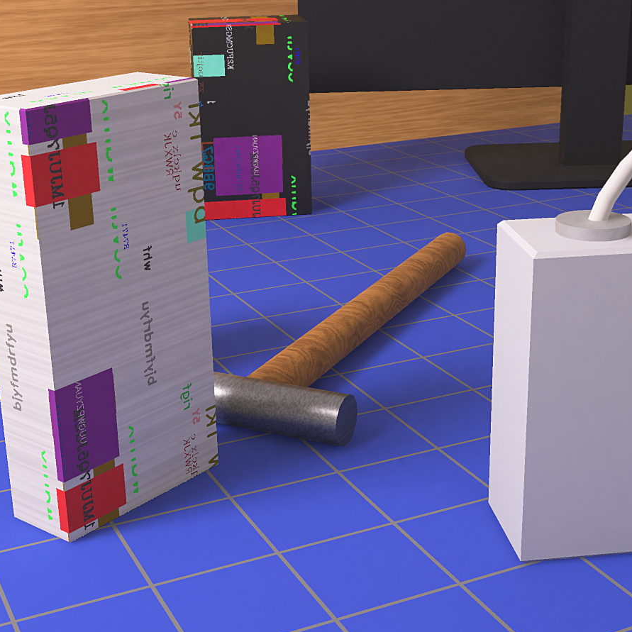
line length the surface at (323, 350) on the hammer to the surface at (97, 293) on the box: 20cm
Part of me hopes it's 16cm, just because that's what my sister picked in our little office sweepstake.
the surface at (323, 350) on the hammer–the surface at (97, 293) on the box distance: 20cm
